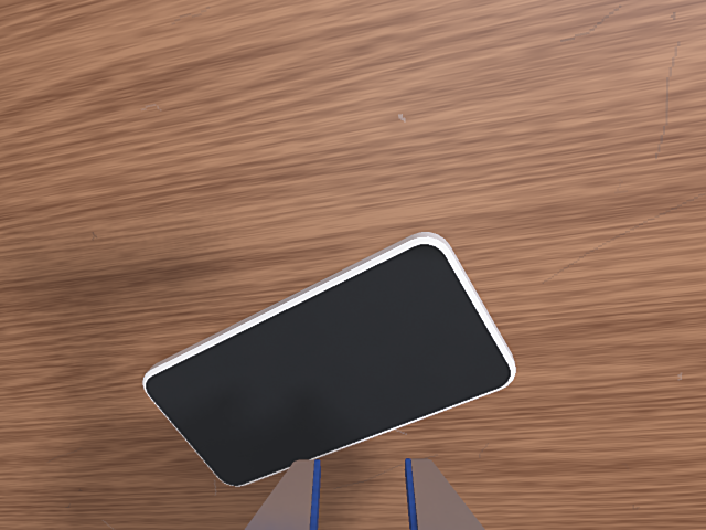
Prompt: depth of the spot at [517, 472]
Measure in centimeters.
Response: approx. 24.1 cm

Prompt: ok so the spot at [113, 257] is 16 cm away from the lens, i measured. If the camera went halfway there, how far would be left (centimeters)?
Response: 8 cm

